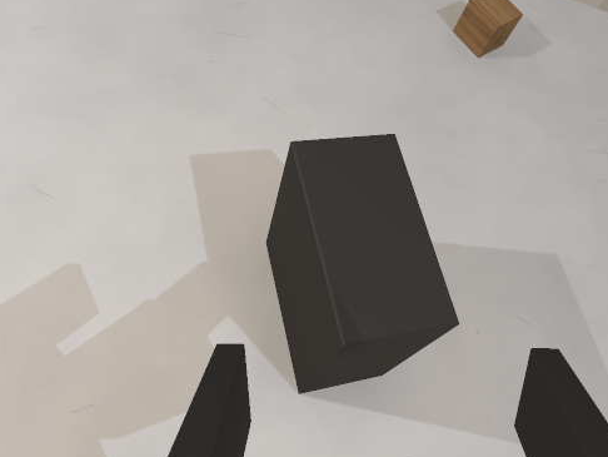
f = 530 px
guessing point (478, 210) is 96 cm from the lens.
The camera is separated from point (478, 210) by 31.5 cm.
